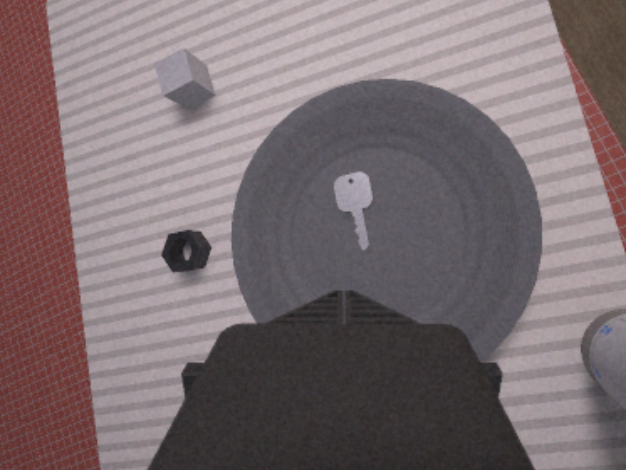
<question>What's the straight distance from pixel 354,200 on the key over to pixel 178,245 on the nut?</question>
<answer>About 158 millimetres, straight-line.</answer>
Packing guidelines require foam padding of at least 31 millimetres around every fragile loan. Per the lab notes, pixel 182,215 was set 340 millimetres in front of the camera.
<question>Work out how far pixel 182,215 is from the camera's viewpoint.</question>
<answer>It's 340 millimetres.</answer>
